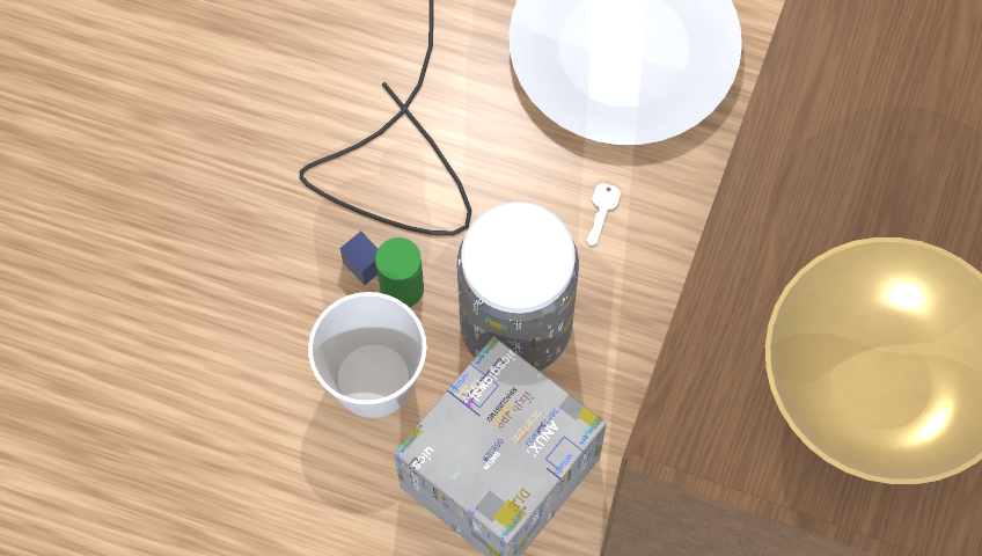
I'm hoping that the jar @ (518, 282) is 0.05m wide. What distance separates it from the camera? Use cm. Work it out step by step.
Real span ≈ 8.3 cm
Opposite edges: (457, 277), (576, 291)
Span in the image = sqrt((576 - 457)^2 + (291 - 277)^2) = 120 px
Focal length ≈ 1980 px
Depth = focal length * real span / span in the image = 1980 * 8.3 / 120 = 136.9 cm
